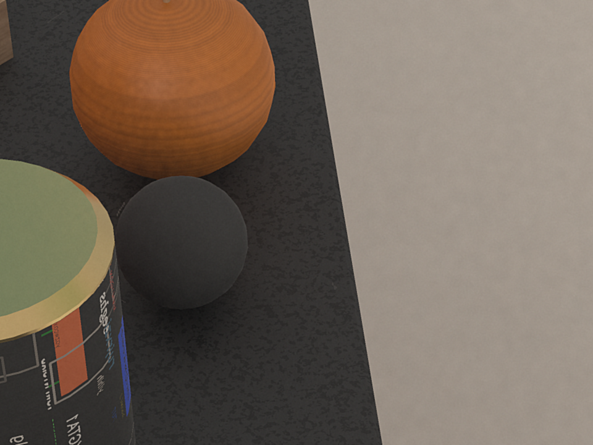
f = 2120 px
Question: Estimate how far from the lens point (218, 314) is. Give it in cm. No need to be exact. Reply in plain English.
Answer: Roughly 69cm from the viewpoint.

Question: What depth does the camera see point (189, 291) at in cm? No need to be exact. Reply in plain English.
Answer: Point (189, 291) sits about 67cm away.

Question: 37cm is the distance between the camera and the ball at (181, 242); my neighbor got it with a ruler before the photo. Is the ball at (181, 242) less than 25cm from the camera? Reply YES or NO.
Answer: NO.

